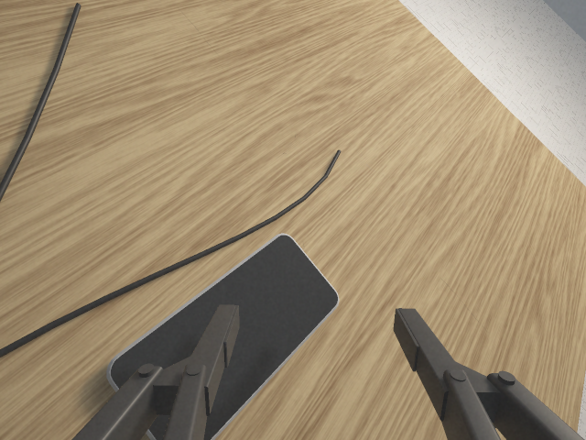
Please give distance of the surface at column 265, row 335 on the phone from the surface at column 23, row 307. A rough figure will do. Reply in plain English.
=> They're about 0.13 m apart.
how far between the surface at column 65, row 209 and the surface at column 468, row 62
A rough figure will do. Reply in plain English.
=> ~2.39 m
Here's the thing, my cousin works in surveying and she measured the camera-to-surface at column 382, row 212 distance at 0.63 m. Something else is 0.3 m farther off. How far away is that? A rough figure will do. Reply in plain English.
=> That comes to 0.93 m.
